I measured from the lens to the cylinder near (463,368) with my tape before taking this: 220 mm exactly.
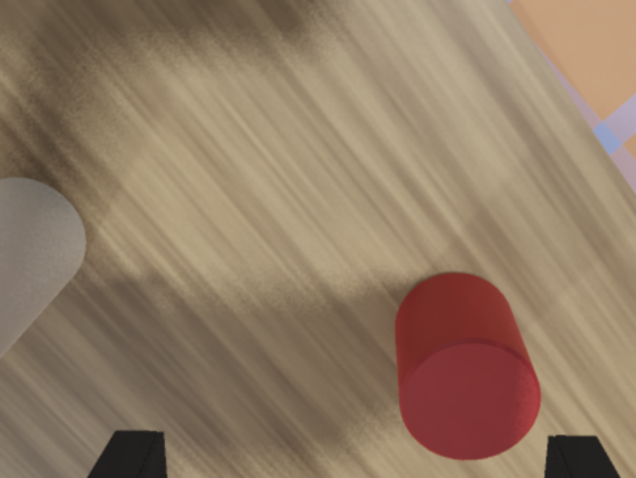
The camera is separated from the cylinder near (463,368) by 220 mm.
